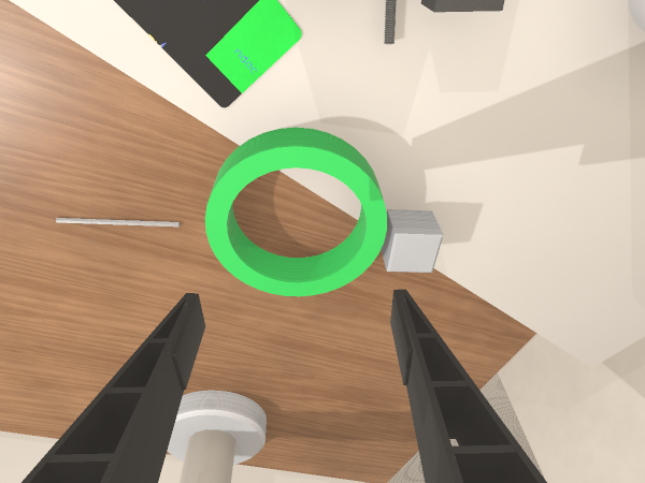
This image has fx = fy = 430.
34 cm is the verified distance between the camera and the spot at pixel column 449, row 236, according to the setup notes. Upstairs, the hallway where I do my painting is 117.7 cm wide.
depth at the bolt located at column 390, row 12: 23.7 cm
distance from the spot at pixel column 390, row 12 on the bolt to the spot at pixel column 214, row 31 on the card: 10 cm
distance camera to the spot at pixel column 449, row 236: 34 cm
